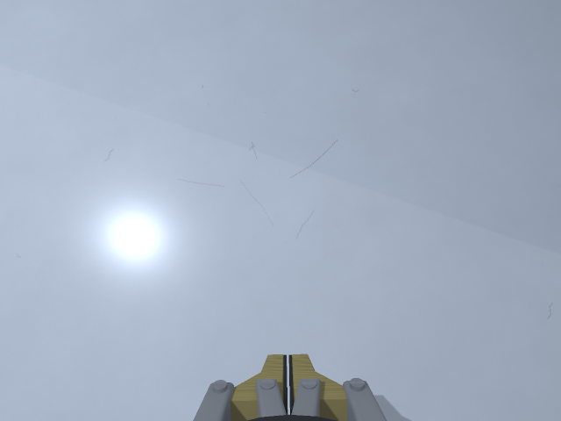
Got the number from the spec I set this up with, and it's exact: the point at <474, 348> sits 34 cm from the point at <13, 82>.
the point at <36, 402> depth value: 19.6 cm.
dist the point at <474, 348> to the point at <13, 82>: 34 cm.
